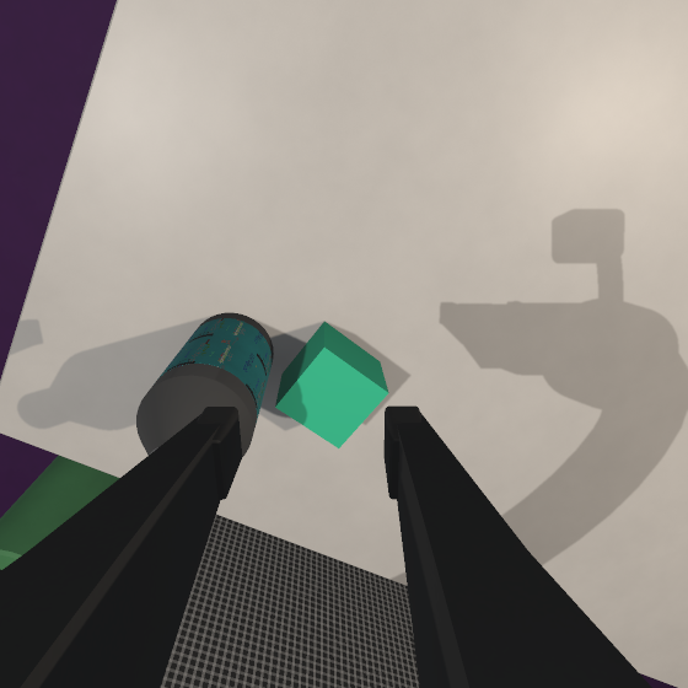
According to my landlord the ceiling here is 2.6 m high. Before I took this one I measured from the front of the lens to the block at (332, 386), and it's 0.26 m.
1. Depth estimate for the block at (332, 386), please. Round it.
0.26 m
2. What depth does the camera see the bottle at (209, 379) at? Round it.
0.2 m
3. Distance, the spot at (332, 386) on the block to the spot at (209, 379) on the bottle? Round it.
0.08 m
